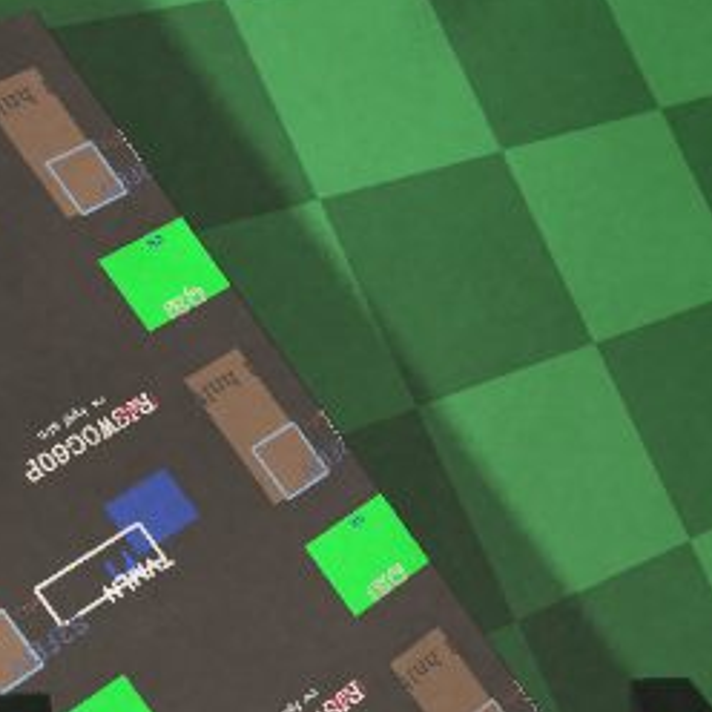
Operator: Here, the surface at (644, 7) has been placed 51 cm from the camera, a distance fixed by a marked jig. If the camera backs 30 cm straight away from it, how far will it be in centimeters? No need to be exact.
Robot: 81
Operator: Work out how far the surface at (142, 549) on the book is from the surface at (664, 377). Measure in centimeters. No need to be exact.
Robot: 19
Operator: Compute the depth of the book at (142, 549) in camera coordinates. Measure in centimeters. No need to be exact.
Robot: 34
